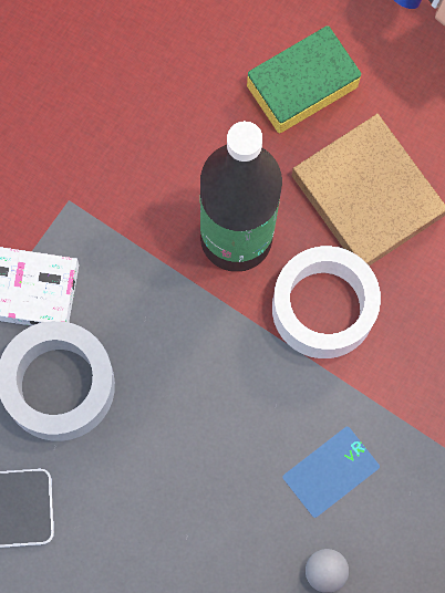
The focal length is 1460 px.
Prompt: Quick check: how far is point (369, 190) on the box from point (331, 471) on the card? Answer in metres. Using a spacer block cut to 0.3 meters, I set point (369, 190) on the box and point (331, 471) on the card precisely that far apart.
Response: 0.3 meters

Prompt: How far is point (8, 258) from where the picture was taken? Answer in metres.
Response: 1.53 meters

